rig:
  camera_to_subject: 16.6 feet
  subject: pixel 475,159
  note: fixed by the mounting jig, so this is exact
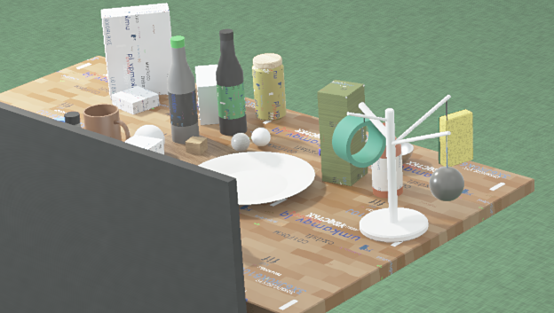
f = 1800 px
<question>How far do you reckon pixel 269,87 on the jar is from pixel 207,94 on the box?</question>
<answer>0.4 feet.</answer>
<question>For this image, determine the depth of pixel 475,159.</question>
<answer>16.6 feet.</answer>
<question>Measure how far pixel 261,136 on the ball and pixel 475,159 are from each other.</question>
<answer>6 feet.</answer>
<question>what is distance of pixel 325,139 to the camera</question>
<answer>10.3 feet.</answer>
